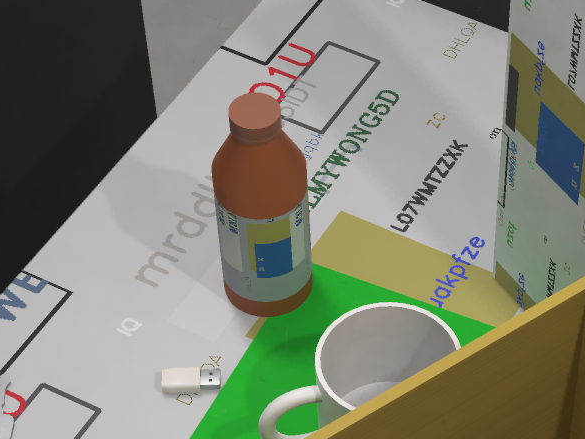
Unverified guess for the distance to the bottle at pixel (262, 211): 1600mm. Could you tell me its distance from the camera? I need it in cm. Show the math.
Physical size ~ 5.5 cm
Endpoints: (215, 207), (308, 201)
Size in pixels = sqrt((308 - 215)**2 + (207 - 201)**2) = 93 px
Focal length ~ 1860 px
Depth = focal length * physical size / size in pixels = 1860 * 5.5 / 93 = 110.0 cm
